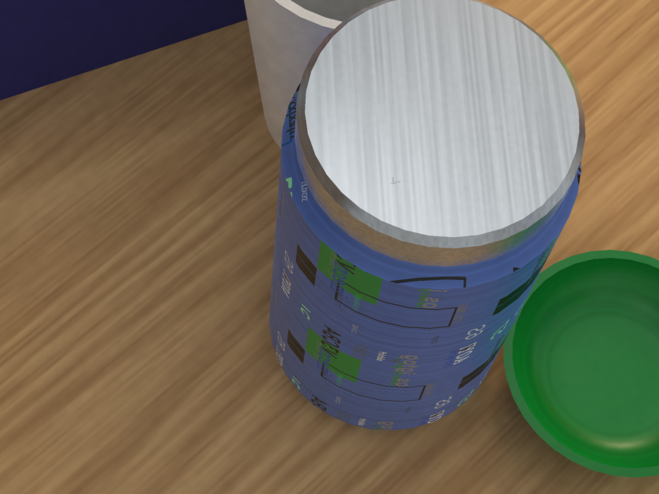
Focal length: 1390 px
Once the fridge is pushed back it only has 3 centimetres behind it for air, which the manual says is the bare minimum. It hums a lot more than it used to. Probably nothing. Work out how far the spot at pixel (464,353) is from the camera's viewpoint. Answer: 39.6 centimetres
